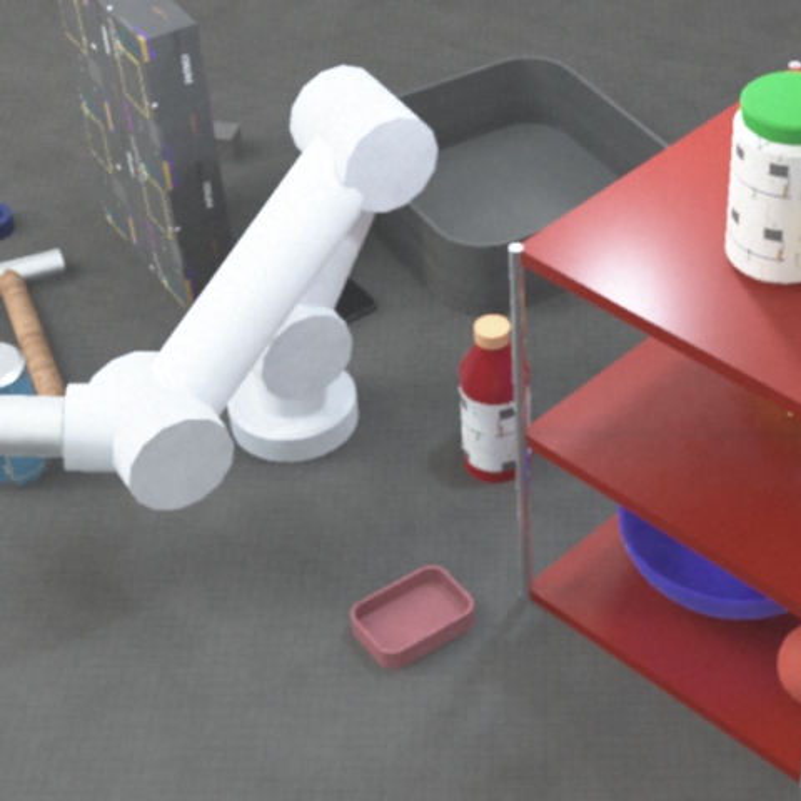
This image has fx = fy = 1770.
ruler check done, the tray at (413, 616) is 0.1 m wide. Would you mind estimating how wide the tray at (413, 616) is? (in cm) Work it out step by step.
True size: about 10.0 cm (as stated)
No estimate is needed, so the answer is 10.0 cm.
